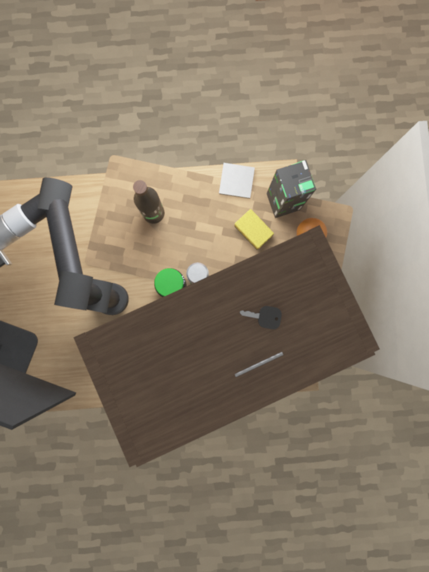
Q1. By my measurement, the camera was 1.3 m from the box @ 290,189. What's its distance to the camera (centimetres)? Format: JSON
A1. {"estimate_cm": 130}

